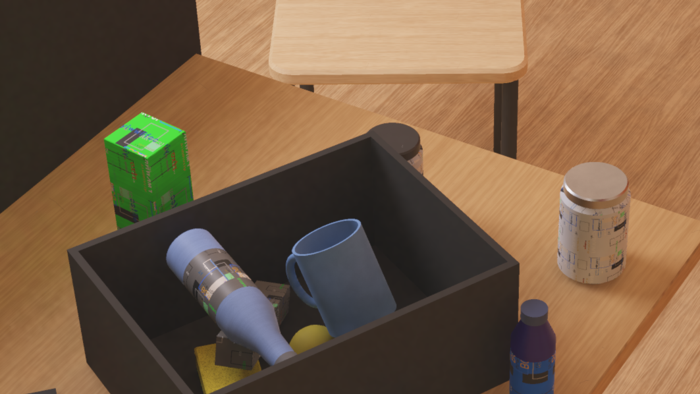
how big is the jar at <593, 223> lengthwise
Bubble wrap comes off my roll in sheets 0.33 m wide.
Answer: I make the jar at <593, 223> about 0.15 m.
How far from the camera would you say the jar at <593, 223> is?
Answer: I'd say 2.16 m.
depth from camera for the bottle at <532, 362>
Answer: 1.99 m or so.
